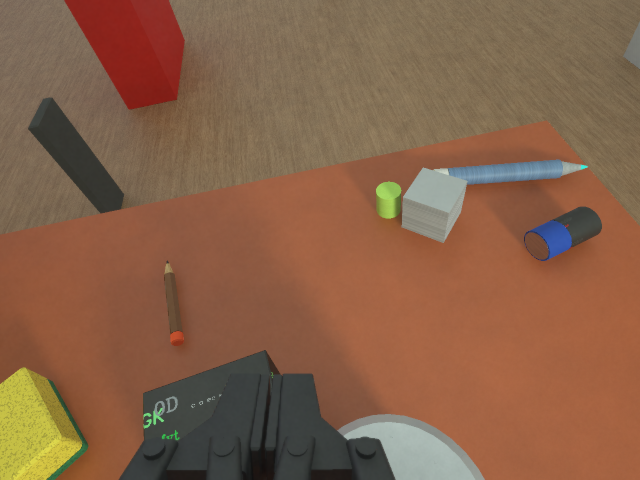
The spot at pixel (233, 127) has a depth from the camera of 1.88 m.
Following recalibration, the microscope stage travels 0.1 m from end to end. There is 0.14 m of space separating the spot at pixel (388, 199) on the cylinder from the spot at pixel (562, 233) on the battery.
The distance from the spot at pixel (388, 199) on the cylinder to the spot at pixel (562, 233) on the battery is 0.14 m.
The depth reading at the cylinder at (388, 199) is 0.36 m.
